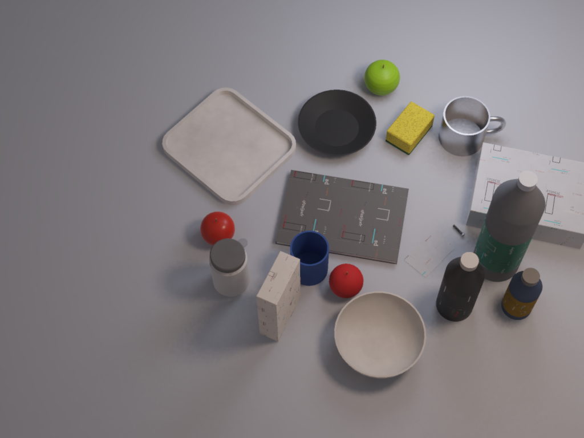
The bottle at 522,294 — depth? Approximately 177 cm
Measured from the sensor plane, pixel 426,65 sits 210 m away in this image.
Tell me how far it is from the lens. Roughly 212 cm. The 210 m figure must have the wrong number or unit.
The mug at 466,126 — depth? Approximately 204 cm
